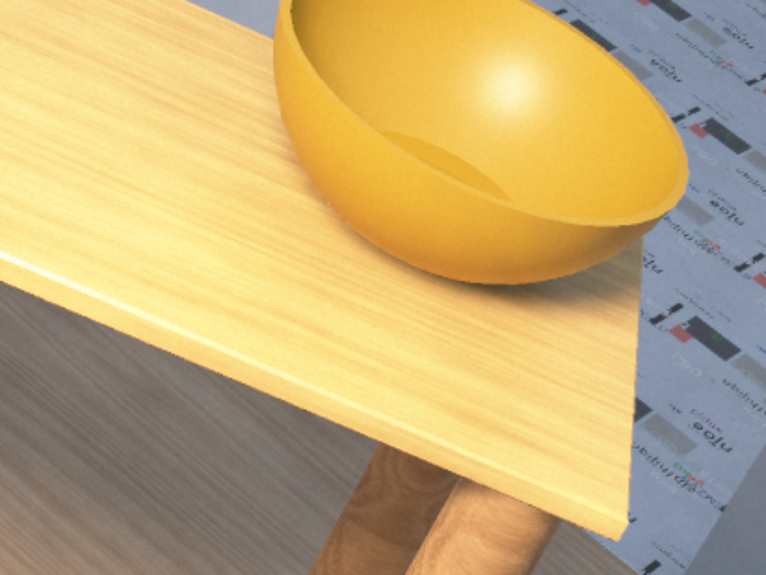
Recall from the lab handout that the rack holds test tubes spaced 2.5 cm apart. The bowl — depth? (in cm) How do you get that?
Real size ~ 11.1 cm
Opposite edges: (274, 35), (655, 225)
Size in pixels = sqrt((655 - 274)**2 + (225 - 35)**2) = 426 px
Focal length ~ 2890 px
Depth = focal length * real size / size in pixels = 2890 * 11.1 / 426 = 75.3 cm
